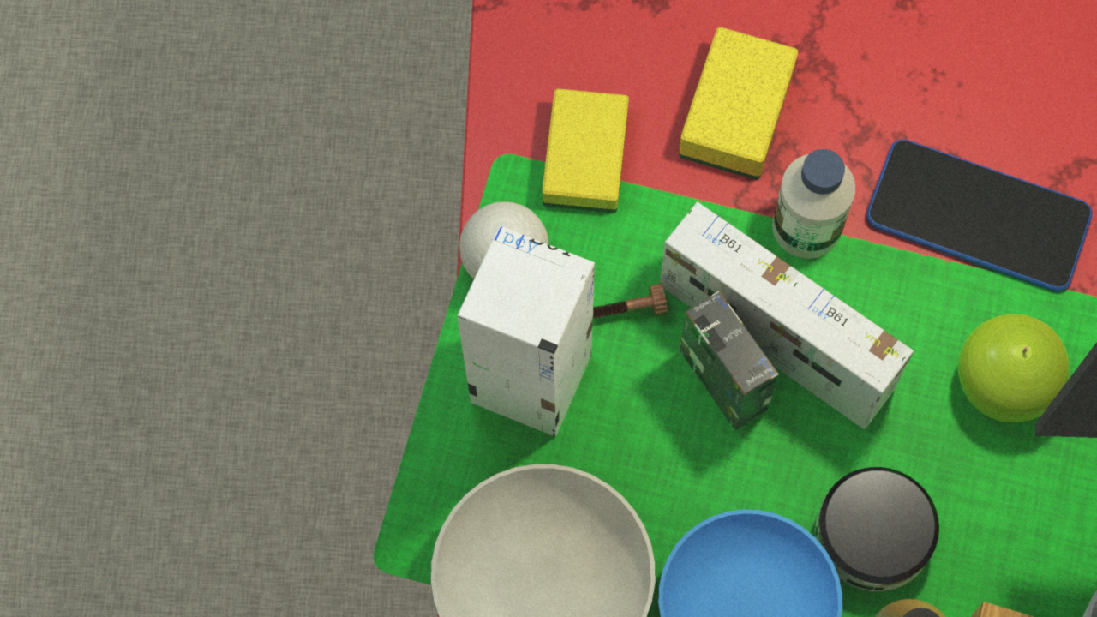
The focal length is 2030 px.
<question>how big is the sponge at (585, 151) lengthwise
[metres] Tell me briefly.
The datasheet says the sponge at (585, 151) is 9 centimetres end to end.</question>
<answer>It's 0.09 m, as stated.</answer>
